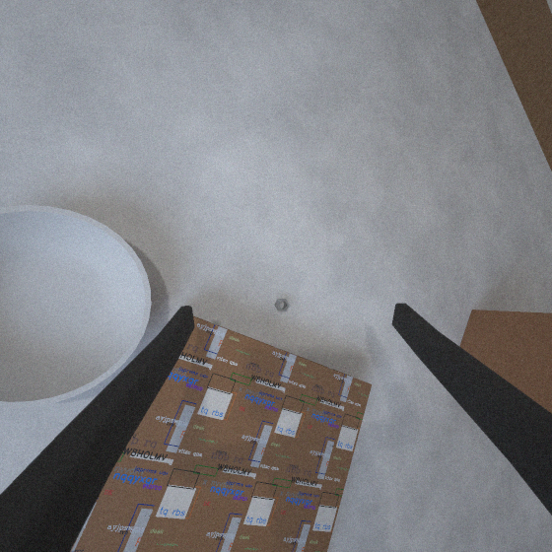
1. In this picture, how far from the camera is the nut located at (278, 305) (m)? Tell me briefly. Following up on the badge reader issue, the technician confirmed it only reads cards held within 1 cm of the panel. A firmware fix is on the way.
I'd say 0.206 metres.
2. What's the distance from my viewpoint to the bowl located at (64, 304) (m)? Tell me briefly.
Its depth is about 0.151 metres.
